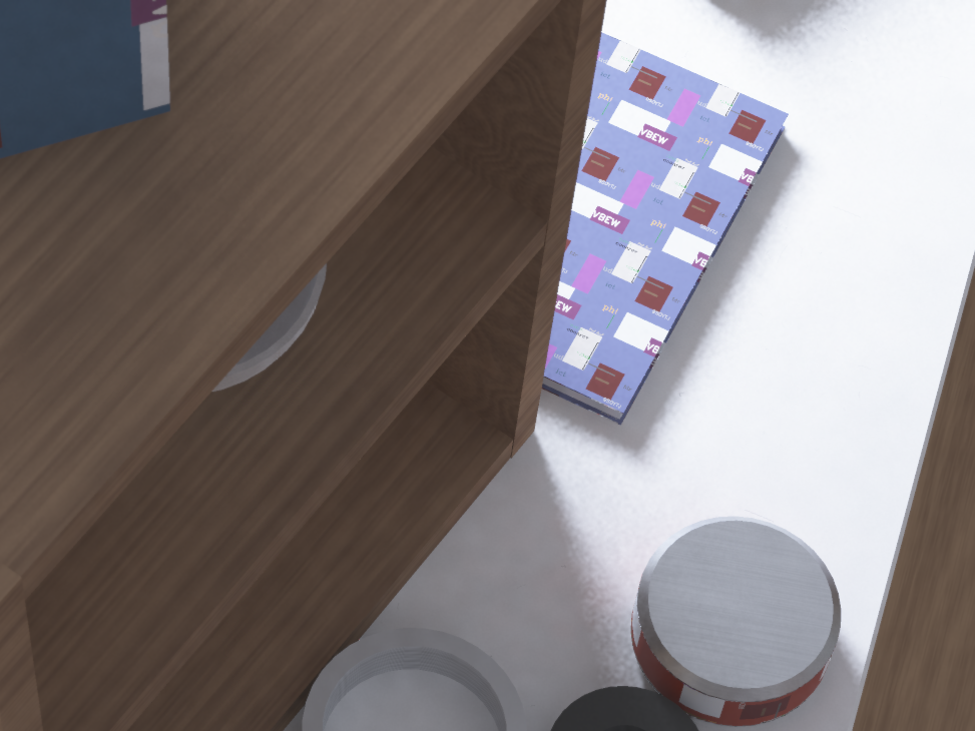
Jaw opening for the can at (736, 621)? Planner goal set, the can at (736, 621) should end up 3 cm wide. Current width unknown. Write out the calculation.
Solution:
Distance from the camera ≈ 135.5 cm
Opposite edges: (636, 596), (835, 646)
Apparent size = √((835 − 636)² + (646 − 596)²) = 205 px
Focal length ≈ 3260 px
Real size = distance from the camera × apparent size ÷ focal length = 135.5 × 205 ÷ 3260 = 8.5 cm
